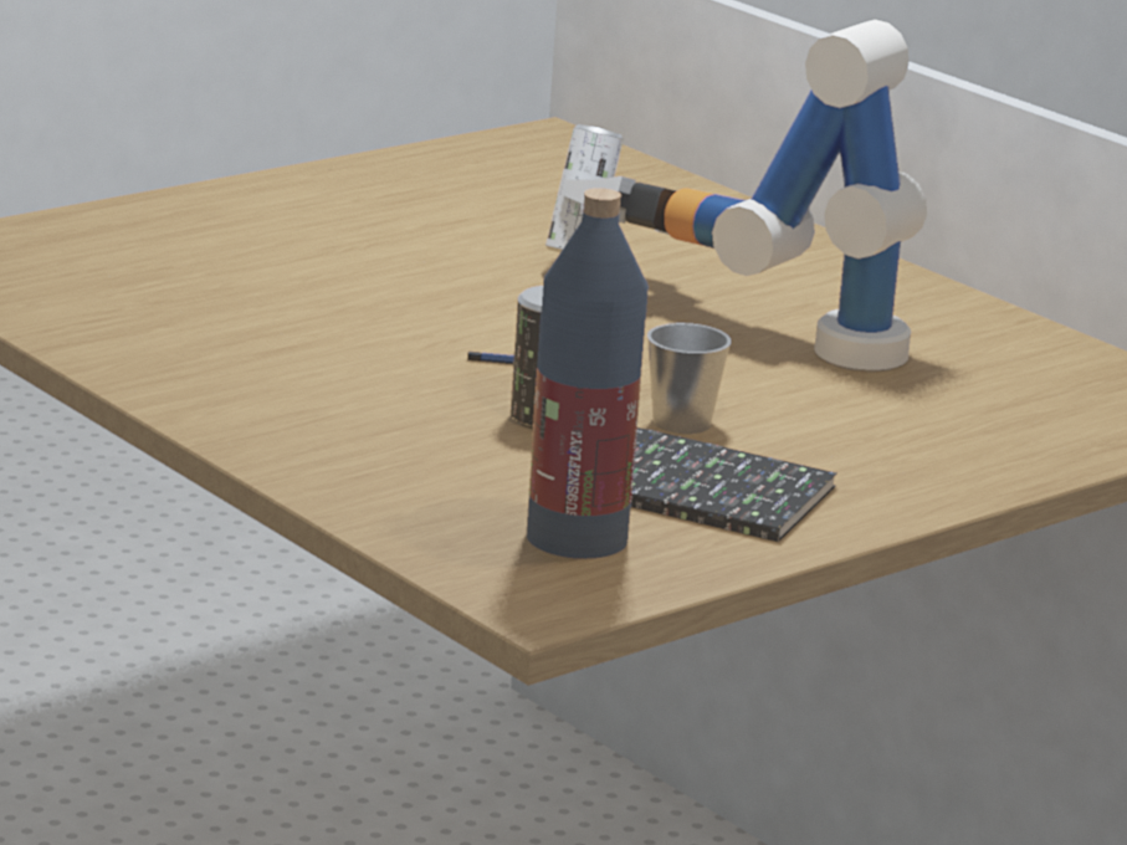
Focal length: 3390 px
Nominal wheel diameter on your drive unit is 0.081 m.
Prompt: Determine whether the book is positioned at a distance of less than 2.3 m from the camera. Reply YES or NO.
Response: NO

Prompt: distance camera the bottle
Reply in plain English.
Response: Somewhere near 2.8 m.

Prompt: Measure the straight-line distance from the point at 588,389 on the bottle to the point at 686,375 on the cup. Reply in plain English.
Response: Around 0.3 m, point to point.

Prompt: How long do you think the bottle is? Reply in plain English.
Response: It's about 0.3 m long.

